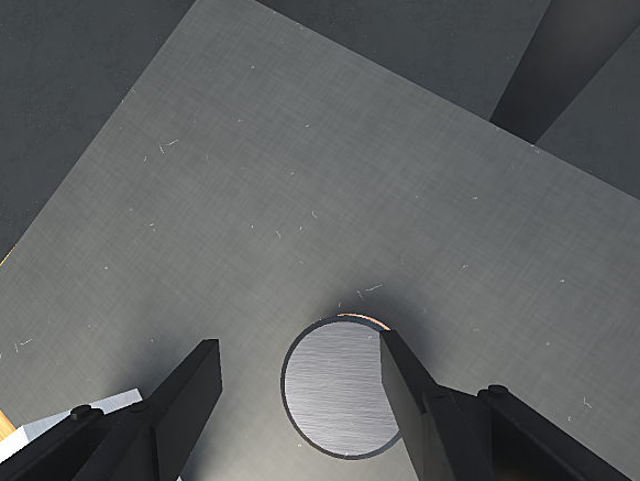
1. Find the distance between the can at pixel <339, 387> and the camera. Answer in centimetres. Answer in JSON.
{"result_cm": 23.2}
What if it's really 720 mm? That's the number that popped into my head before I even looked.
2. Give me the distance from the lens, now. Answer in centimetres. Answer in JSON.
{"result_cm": 23.2}
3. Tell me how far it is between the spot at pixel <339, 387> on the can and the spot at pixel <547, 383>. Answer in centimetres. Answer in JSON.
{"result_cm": 13.2}
